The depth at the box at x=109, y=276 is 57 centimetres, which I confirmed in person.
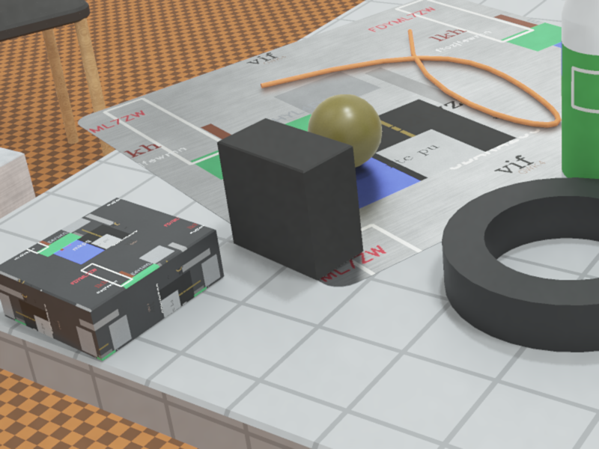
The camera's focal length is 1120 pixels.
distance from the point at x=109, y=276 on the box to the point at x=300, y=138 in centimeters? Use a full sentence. The 3D distance between the point at x=109, y=276 on the box and the point at x=300, y=138 comes to 12.7 centimetres.
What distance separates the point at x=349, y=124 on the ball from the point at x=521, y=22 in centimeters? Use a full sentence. As the crow flies, the point at x=349, y=124 on the ball to the point at x=521, y=22 is 29.2 centimetres.
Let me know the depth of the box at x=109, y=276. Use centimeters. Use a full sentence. The range from the camera to the box at x=109, y=276 is 57 centimetres.
